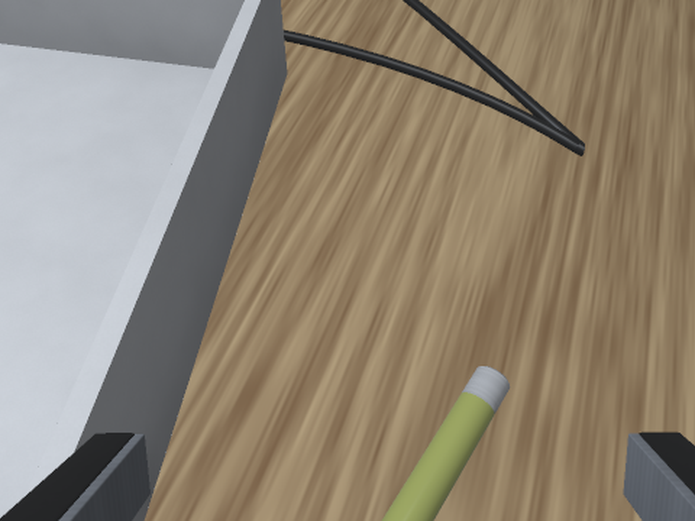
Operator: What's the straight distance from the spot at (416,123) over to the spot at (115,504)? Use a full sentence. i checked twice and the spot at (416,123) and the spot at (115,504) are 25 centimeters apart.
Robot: A straight line from the spot at (416,123) to the spot at (115,504) would be 25 centimeters long.
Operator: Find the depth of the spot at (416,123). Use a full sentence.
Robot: Measured from the camera, the spot at (416,123) is 29.5 centimeters away.
